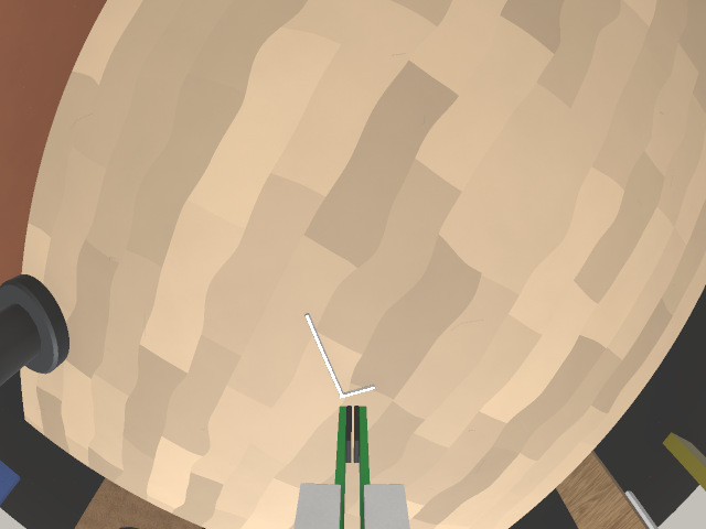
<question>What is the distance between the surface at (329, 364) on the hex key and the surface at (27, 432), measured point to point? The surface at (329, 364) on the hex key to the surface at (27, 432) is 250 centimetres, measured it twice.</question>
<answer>250 centimetres</answer>
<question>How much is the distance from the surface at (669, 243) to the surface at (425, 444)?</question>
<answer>approx. 28 centimetres</answer>
